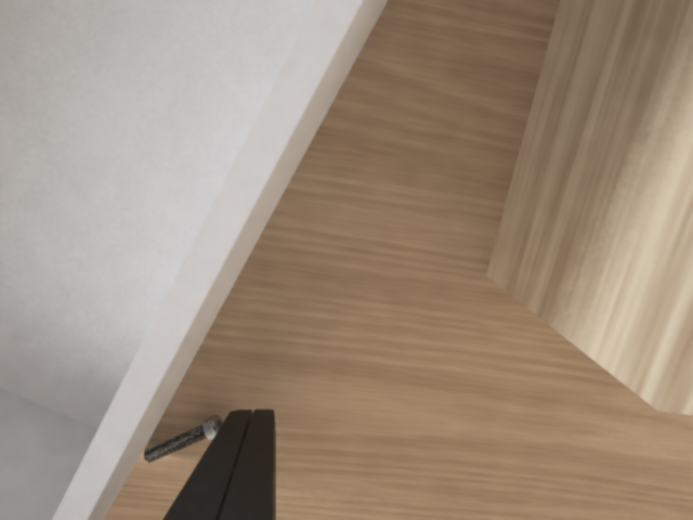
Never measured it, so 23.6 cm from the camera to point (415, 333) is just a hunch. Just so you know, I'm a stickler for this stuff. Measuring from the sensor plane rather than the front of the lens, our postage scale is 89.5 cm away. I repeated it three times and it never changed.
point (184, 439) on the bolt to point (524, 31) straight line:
13.6 cm
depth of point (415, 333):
11.8 cm
